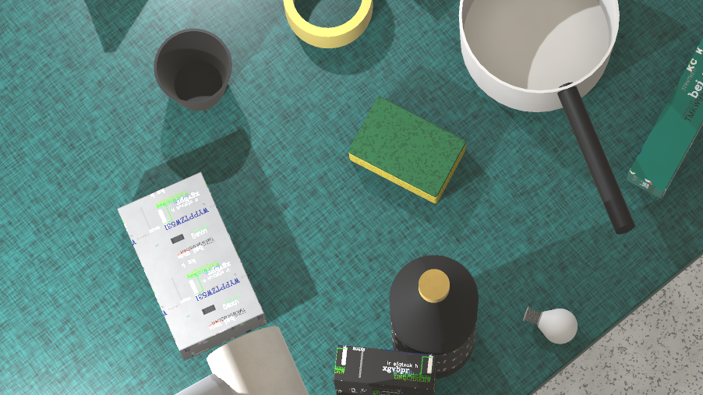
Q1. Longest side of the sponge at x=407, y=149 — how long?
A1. 0.11 m

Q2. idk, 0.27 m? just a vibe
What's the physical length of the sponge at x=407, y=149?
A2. 0.11 m

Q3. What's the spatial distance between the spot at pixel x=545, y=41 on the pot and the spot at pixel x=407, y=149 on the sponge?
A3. 0.2 m

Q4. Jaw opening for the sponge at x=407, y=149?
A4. 0.07 m

